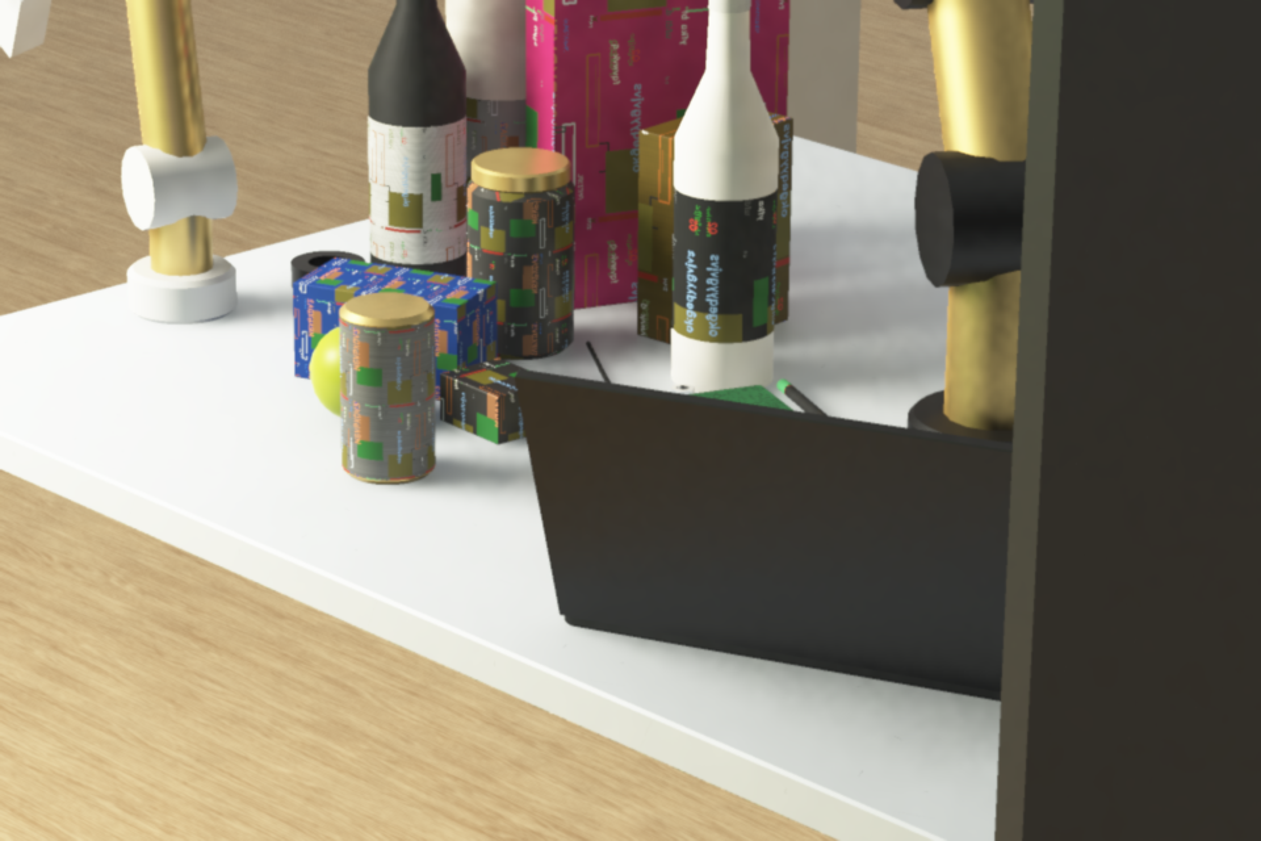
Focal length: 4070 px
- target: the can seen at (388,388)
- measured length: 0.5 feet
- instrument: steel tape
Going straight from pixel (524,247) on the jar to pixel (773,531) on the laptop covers 2.4 feet.
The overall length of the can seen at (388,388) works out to 0.5 feet.
